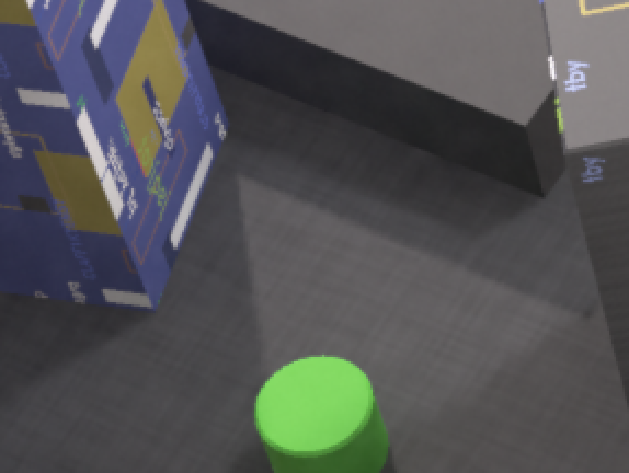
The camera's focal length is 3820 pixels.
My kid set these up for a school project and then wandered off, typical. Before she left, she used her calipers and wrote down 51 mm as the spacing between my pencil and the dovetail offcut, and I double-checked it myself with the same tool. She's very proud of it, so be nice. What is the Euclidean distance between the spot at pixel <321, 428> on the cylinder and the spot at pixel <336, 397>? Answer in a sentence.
It comes to 10 mm.
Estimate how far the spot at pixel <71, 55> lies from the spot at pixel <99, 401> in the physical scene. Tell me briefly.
About 105 mm, straight-line.
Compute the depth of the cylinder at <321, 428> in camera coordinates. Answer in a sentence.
I'd say 947 mm.
